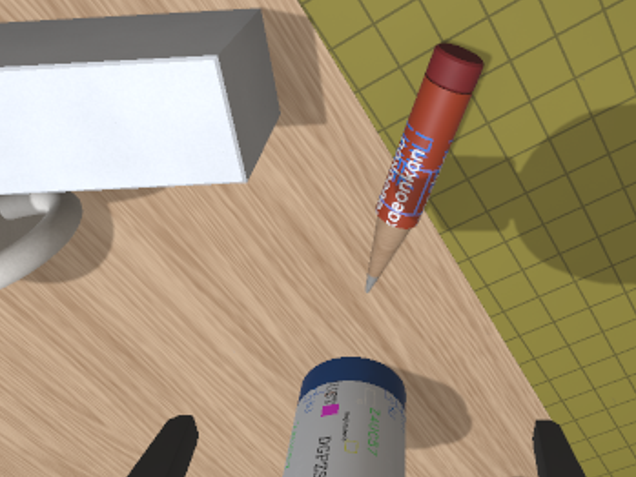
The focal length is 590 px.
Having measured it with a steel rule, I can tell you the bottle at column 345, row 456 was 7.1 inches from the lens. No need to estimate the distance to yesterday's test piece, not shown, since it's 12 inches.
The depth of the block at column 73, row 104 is 5 inches.
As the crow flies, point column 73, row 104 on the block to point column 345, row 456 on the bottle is 4.7 inches.
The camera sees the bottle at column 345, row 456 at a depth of 7.1 inches.
